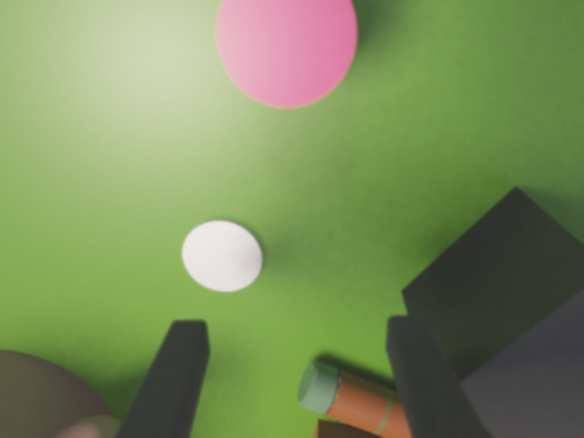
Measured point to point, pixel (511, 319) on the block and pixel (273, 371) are 82 mm apart.
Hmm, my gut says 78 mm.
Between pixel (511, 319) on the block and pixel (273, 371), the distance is 82 mm.
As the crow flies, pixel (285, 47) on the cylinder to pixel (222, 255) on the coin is 70 mm.
